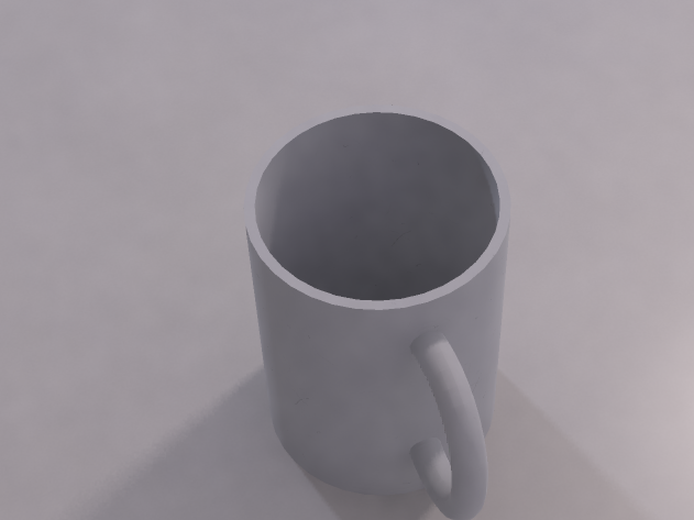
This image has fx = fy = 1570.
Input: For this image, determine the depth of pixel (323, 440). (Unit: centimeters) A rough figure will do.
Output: 47 centimeters
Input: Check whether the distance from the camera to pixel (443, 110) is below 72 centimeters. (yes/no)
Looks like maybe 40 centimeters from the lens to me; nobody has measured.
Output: Yes
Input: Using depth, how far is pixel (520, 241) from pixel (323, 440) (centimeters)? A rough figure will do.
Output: 12 centimeters
